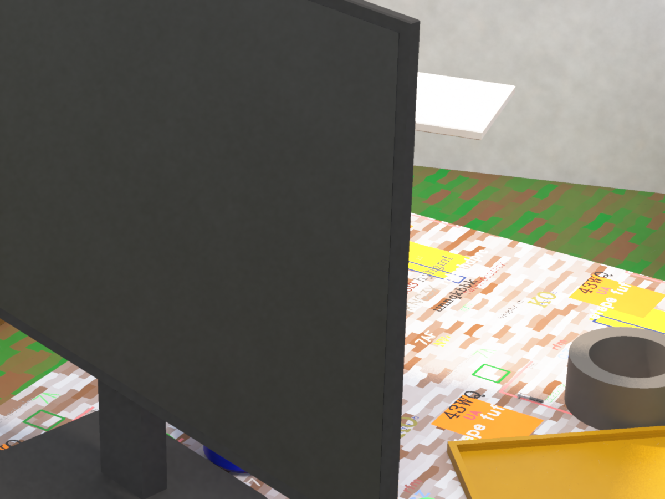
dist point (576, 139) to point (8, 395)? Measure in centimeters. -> 149.8 centimeters
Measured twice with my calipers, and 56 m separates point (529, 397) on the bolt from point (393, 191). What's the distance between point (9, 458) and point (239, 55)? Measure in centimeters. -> 48.5 centimeters
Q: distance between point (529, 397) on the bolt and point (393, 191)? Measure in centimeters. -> It looks closer to 55.9 centimeters, so I'd double-check that 56 m.
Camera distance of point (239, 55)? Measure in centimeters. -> 121.5 centimeters
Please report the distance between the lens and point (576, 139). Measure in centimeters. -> 415.1 centimeters
